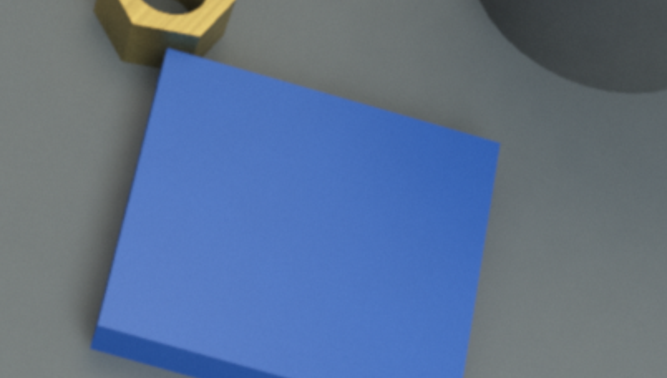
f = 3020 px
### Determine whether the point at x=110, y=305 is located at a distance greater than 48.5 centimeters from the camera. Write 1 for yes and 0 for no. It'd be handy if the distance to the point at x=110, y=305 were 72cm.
1

